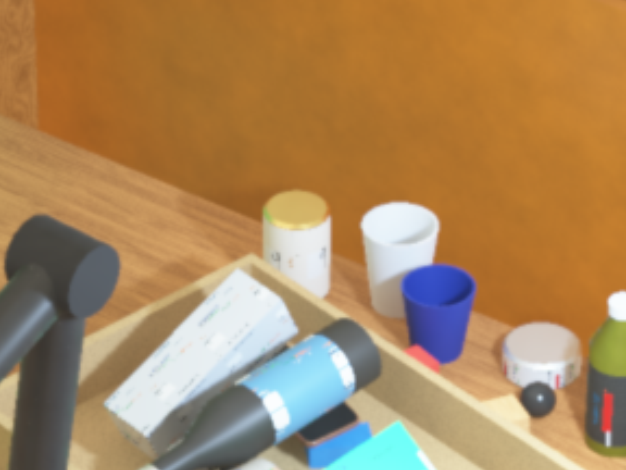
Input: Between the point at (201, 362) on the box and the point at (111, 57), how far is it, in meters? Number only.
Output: 0.8
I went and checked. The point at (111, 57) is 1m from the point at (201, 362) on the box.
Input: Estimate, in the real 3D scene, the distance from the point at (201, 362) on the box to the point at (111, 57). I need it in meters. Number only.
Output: 1
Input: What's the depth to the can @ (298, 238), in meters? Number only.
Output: 5.9
